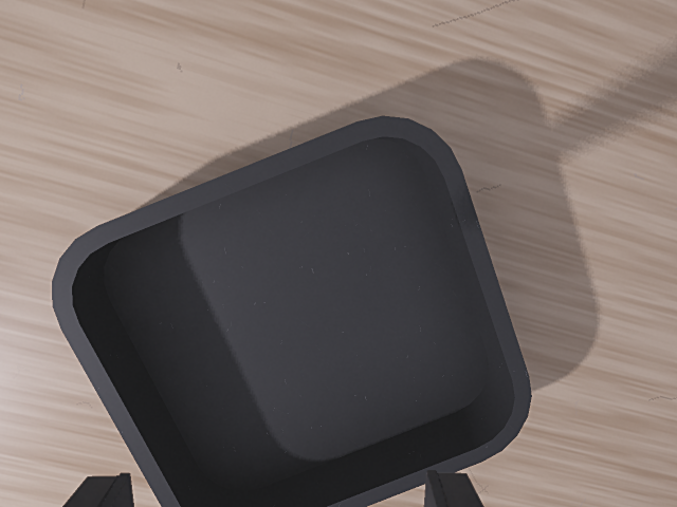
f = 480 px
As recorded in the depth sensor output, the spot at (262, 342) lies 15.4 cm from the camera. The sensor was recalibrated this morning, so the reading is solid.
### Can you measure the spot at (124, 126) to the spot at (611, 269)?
I get 16.1 cm.

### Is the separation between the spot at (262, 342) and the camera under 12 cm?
No.

